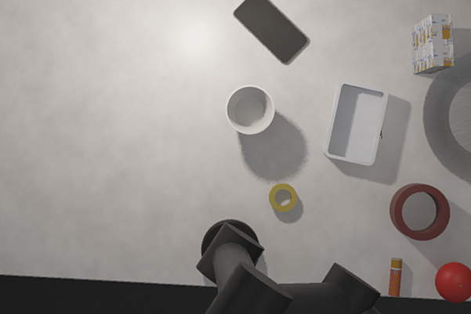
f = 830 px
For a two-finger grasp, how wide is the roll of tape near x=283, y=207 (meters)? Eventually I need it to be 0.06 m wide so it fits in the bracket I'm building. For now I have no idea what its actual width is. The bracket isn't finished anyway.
0.05
